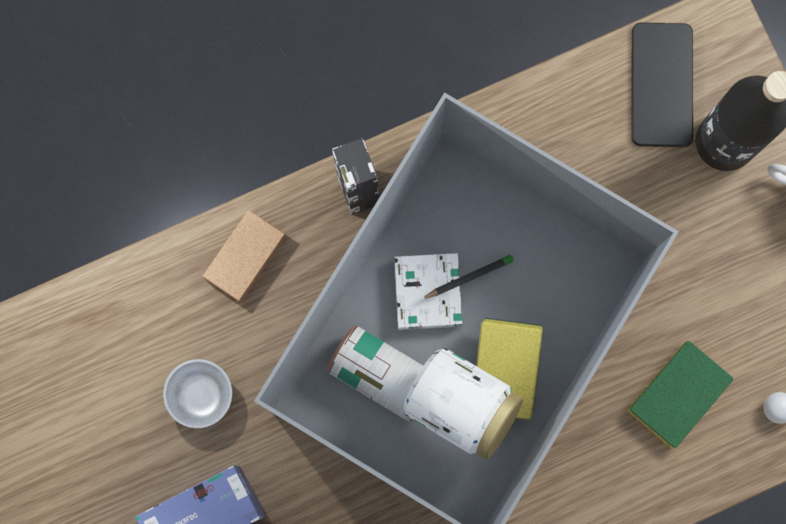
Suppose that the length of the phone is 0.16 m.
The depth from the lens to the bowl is 2.11 m.
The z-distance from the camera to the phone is 2.15 m.
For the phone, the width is 0.08 m.
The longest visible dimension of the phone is 0.16 m.
